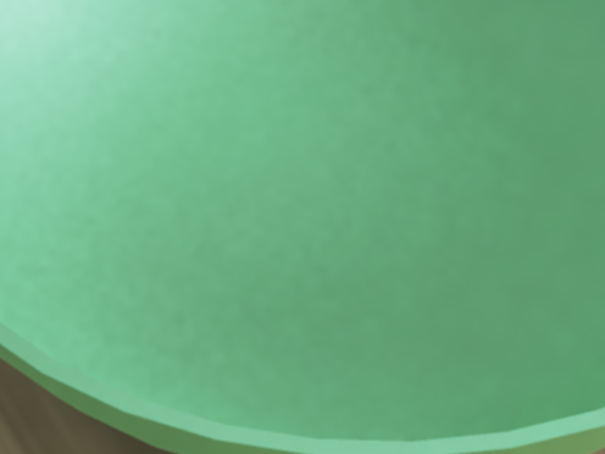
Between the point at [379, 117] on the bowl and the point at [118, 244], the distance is 5 cm.
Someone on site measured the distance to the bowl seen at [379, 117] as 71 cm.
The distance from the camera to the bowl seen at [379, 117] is 71 cm.
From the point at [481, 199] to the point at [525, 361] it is 3.6 cm.
